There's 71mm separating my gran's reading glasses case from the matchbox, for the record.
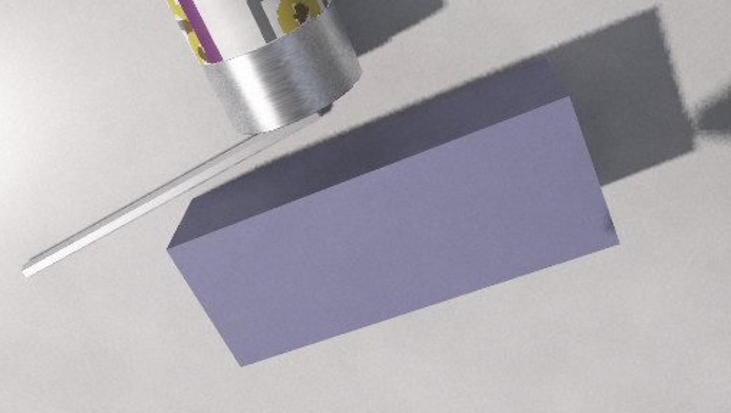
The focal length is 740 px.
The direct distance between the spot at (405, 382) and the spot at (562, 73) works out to 83mm.
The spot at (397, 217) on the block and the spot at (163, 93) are 55mm apart.
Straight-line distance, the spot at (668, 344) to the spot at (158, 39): 132mm.
